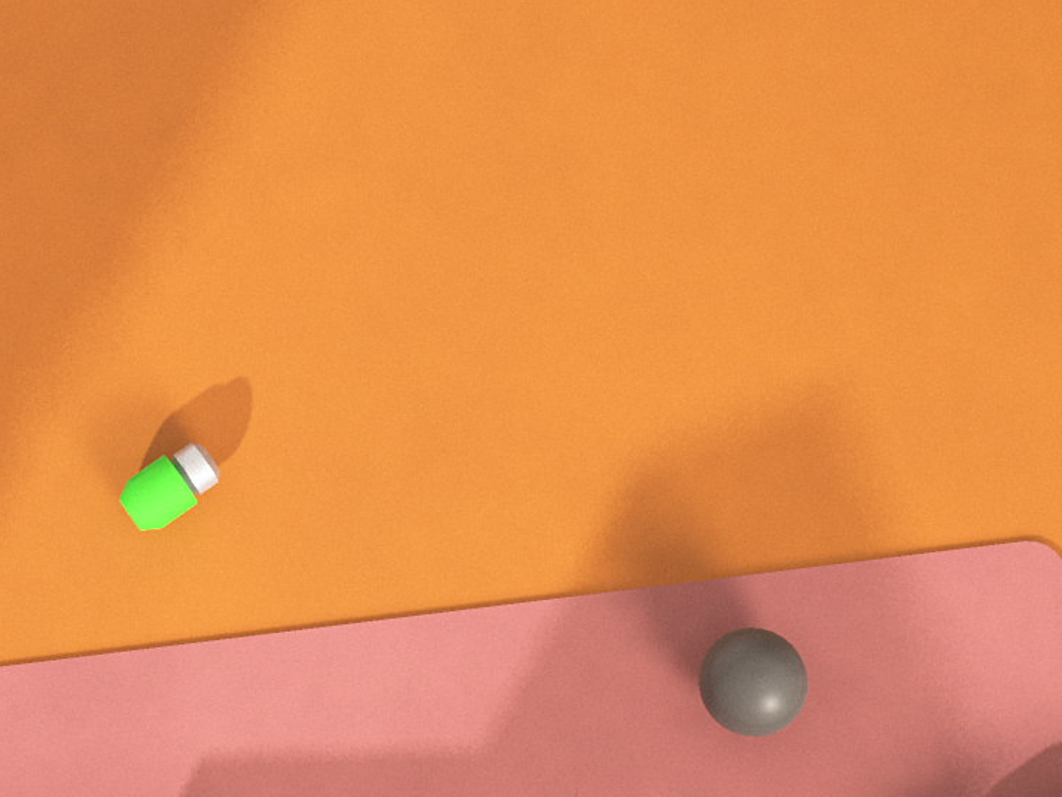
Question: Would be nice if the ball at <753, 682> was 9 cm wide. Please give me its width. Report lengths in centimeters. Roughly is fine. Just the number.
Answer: 4

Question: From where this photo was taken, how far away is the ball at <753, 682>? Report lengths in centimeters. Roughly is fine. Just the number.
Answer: 105

